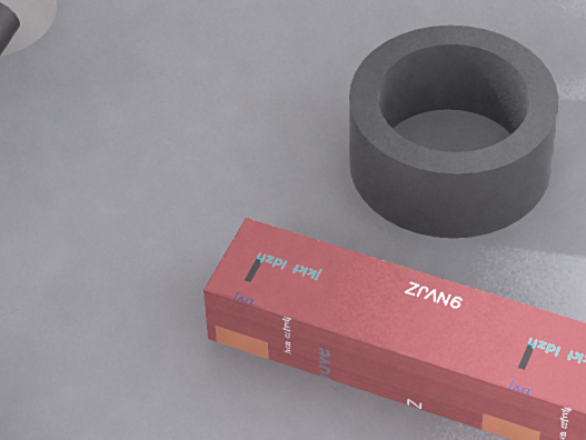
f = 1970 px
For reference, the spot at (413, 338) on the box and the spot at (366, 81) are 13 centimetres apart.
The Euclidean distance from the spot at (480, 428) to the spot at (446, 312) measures 5 centimetres.
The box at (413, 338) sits 74 centimetres from the camera.
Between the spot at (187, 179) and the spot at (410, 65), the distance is 11 centimetres.
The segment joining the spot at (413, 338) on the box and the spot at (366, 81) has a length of 13 centimetres.
